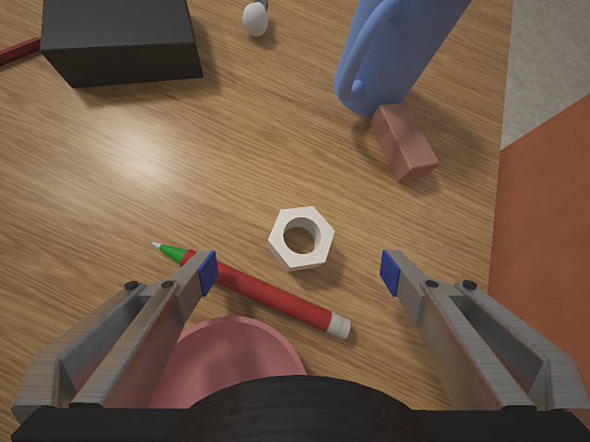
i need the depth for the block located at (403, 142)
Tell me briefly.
Estimated at 184 mm.
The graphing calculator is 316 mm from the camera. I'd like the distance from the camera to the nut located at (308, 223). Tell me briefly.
About 159 mm from the camera.
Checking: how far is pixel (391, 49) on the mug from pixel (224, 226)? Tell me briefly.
It comes to 172 mm.
